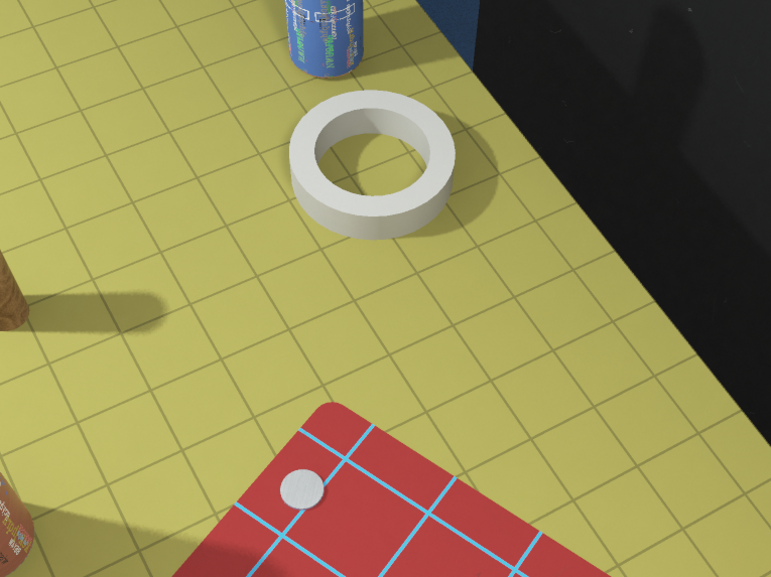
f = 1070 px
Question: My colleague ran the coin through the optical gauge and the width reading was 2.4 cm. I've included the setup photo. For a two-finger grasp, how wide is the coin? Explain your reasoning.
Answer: True size ≈ 2.4 cm (as stated)
Answer: 2.4 cm
